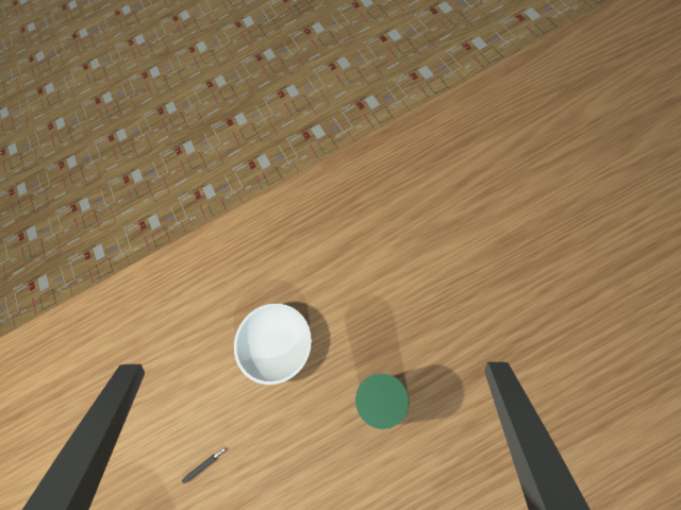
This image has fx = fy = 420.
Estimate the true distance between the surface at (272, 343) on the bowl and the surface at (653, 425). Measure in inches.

About 15.3 inches

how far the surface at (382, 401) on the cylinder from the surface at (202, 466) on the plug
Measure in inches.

About 8.5 inches

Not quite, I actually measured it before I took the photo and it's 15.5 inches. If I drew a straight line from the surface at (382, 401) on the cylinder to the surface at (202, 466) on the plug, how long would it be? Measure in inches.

15.5 inches

